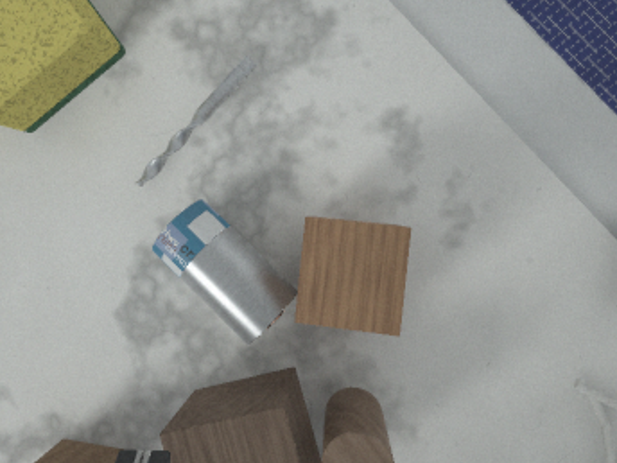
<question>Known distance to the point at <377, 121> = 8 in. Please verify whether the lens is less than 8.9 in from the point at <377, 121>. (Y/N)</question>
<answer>Y</answer>
